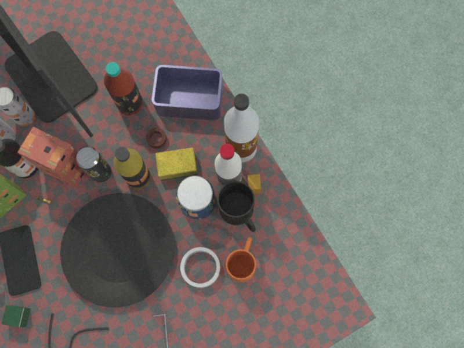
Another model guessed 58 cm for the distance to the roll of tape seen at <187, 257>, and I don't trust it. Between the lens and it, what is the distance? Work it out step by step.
Physical size ≈ 9.1 cm
Edge pixels: (180, 267), (220, 267)
Apparent size = 220 − 180 = 40 px
Focal length ≈ 550 px
Depth = focal length × physical size / apparent size = 550 × 9.1 / 40 = 125.1 cm
